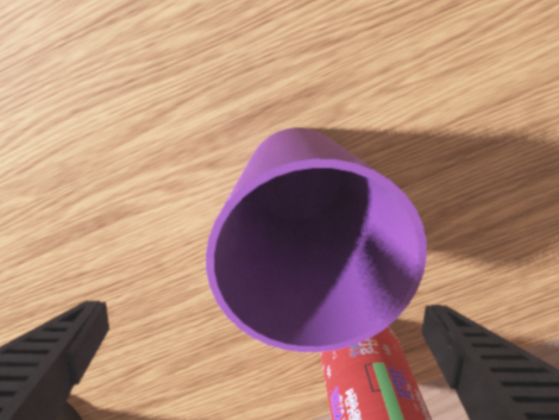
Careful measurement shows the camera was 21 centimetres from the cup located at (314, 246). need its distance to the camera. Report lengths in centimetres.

21 centimetres

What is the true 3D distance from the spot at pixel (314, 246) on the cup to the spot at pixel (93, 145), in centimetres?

11.9 centimetres

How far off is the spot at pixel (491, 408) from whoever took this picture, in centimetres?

8.7 centimetres

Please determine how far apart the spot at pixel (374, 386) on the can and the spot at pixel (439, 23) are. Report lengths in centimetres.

16.9 centimetres

